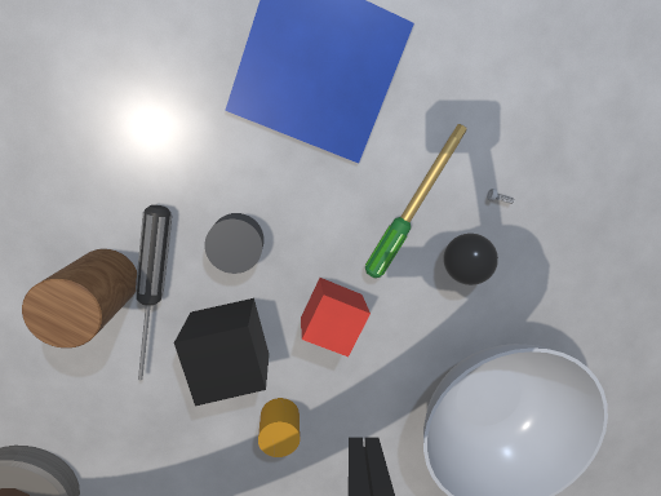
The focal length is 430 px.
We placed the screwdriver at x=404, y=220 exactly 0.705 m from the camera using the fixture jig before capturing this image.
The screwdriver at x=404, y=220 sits 0.705 m from the camera.
